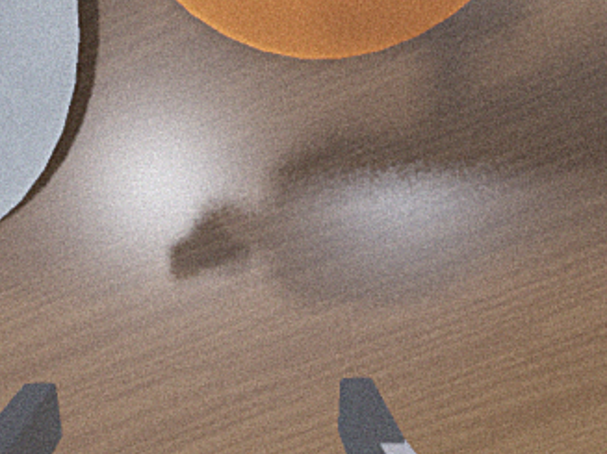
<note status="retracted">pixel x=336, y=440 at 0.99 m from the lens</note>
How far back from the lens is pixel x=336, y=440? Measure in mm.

255

